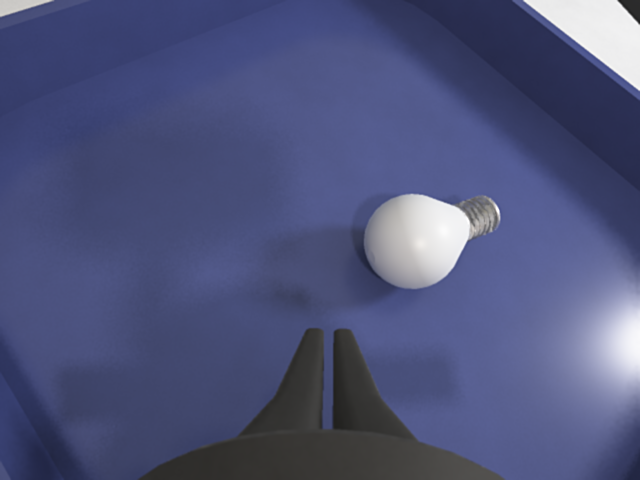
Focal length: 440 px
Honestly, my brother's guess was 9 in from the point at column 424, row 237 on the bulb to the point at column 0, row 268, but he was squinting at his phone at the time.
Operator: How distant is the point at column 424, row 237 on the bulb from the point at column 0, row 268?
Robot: ~6 in
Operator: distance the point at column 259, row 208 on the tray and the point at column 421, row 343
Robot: ~4 in
